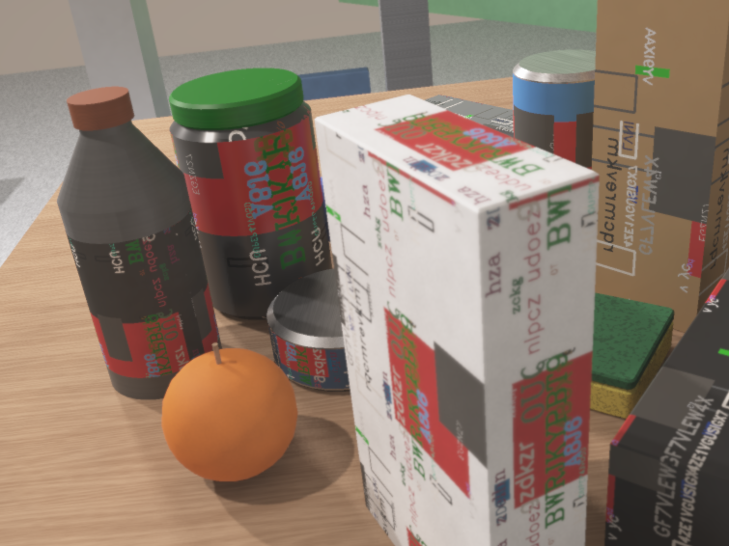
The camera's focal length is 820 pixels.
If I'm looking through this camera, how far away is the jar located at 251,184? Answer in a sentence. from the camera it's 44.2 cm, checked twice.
I'll go with the given 44.2 cm.
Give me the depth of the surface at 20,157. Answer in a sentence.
That's 323.7 cm.
